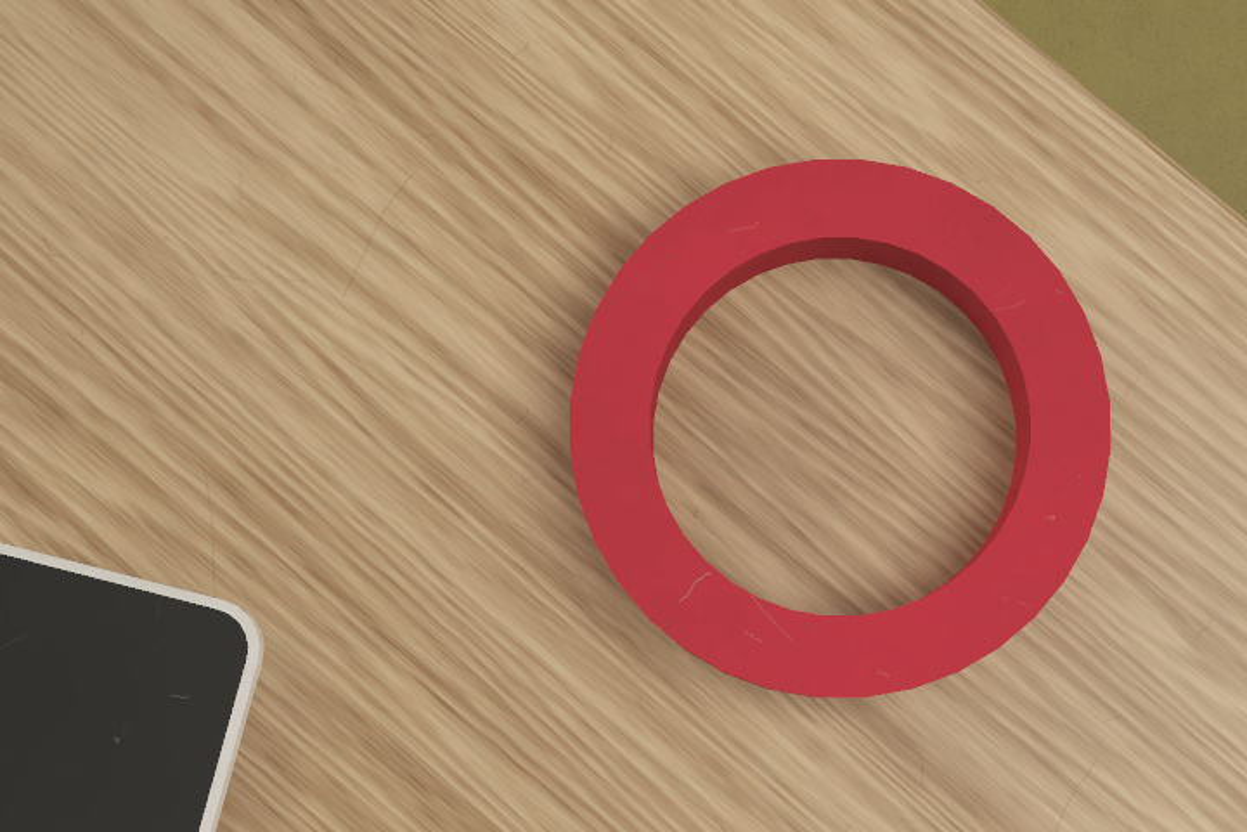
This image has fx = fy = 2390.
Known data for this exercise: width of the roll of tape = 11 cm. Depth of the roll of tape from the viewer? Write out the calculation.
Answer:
True size = 11.0 cm (as stated)
Edges: (570, 428), (1109, 428)
Apparent size = 1109 - 570 = 539 px
Depth = focal length * true size / apparent size = 2390 * 11.0 / 539 = 48.8 cm
